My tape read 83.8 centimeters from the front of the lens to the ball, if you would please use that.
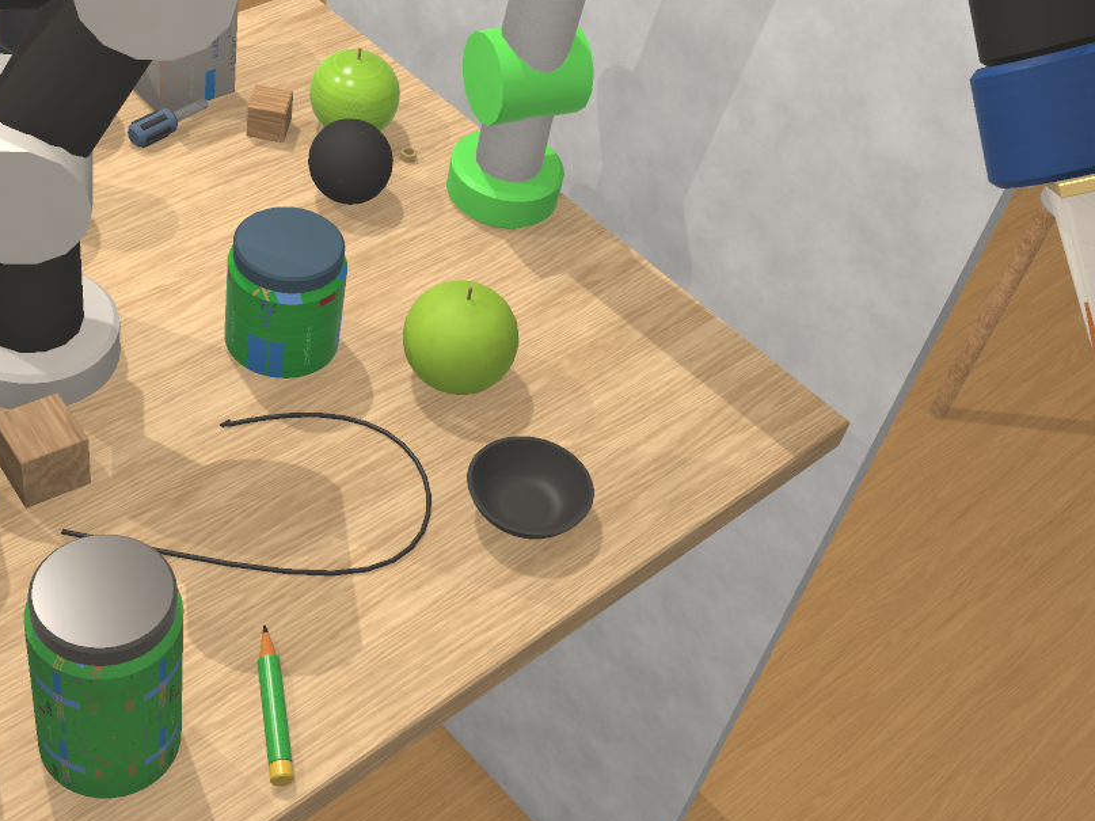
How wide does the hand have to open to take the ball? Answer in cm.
4.6 centimeters
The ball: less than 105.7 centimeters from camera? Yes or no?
Yes.
